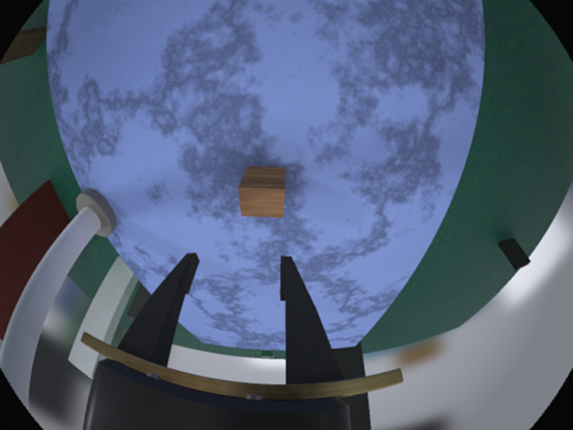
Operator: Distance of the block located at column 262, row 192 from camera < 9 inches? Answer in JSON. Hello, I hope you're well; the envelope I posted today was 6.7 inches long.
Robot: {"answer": true}
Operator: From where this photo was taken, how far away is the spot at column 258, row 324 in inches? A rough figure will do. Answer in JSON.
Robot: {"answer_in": 18}
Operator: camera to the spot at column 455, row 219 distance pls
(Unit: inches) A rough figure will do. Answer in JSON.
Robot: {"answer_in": 46}
